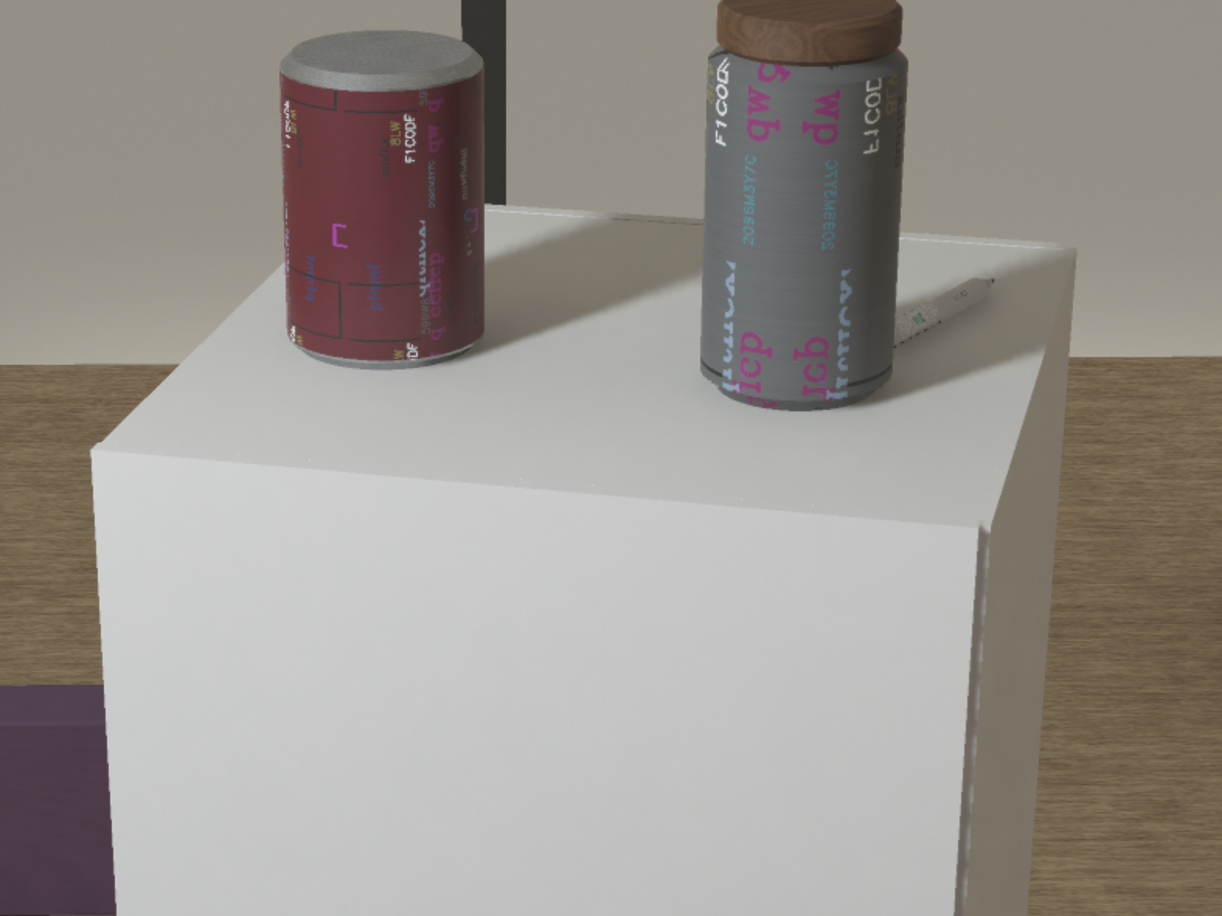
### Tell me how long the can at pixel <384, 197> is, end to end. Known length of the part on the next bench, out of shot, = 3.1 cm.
12.4 cm

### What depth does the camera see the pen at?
125.6 cm

